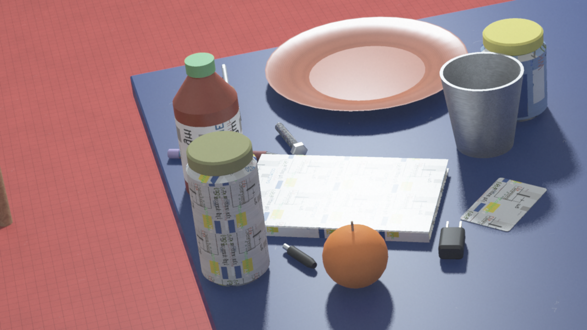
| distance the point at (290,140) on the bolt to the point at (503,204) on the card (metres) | 0.26 |
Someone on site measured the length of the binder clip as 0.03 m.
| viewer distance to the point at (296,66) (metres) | 1.87 |
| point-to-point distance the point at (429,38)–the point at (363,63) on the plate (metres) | 0.09 |
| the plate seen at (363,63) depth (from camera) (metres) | 1.87 |
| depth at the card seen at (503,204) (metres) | 1.58 |
